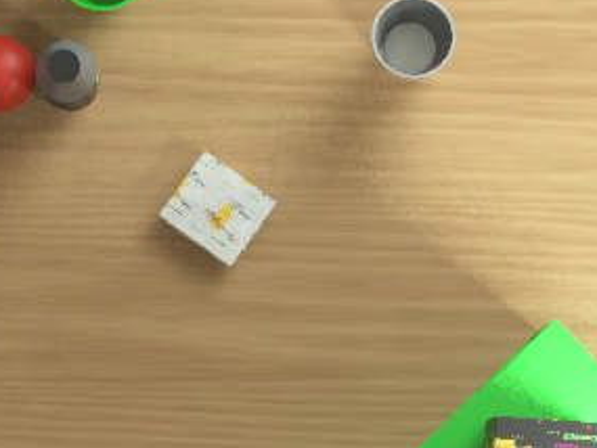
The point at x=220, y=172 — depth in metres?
4.5 meters
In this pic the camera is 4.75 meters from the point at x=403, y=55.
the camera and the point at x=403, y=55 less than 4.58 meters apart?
No
